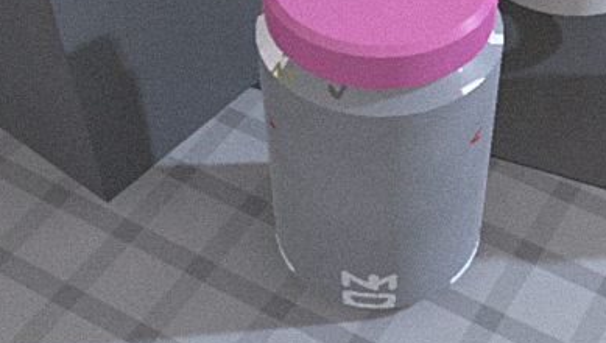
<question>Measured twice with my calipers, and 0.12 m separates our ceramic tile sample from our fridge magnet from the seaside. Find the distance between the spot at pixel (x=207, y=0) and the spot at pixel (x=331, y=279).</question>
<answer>0.102 m</answer>
